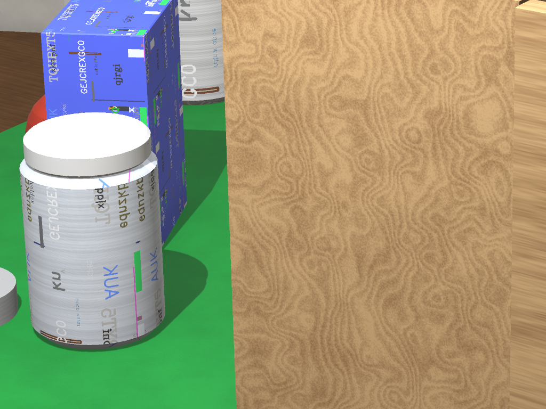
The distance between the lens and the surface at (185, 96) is 177 centimetres.
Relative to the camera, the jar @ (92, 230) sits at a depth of 133.3 centimetres.
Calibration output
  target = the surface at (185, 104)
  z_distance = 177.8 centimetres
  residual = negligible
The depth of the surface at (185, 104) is 177.8 centimetres.
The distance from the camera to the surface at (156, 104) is 147.8 centimetres.
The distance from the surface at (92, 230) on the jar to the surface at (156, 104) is 16.9 centimetres.
